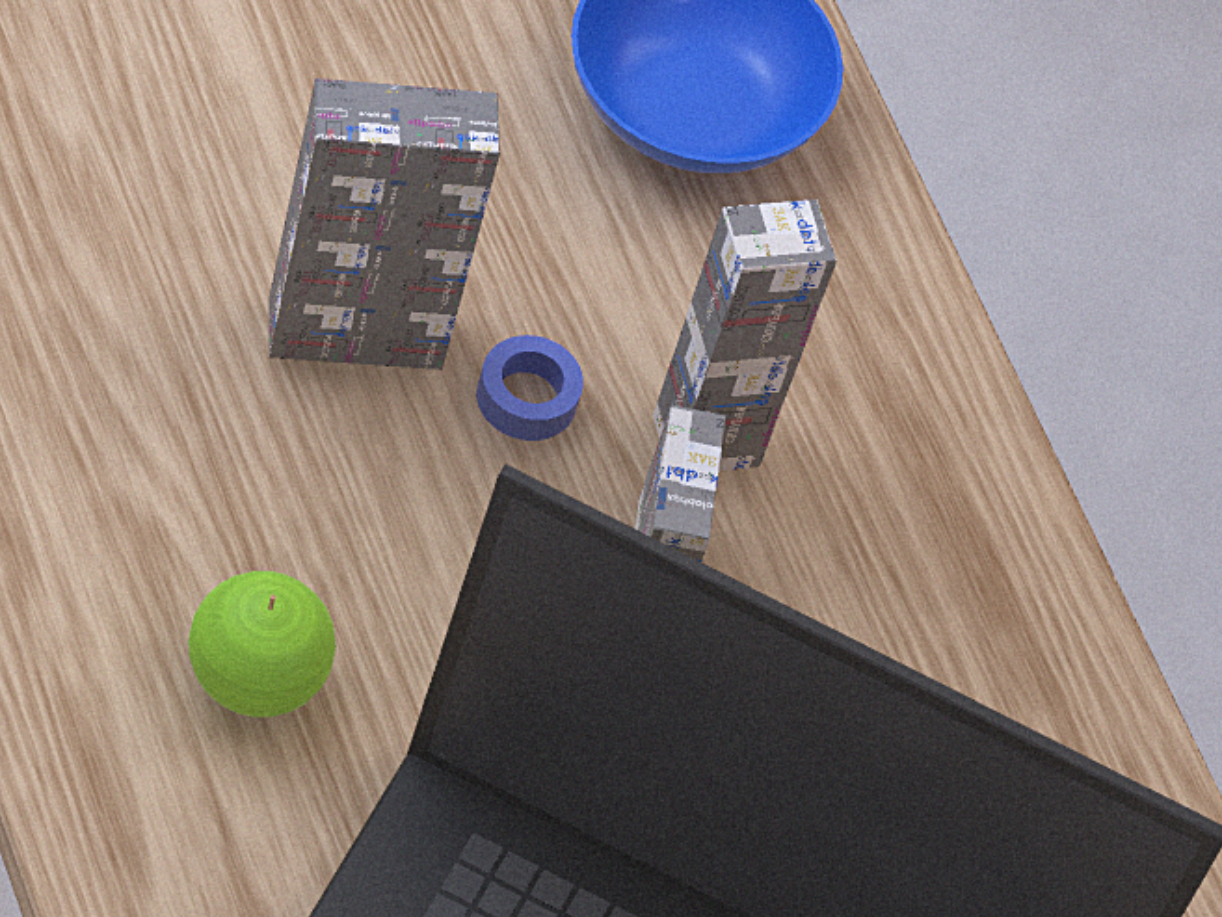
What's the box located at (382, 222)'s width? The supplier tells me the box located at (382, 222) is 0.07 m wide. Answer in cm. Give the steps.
Physical span = 7.0 cm (from the question)
So the width is 7.0 cm.
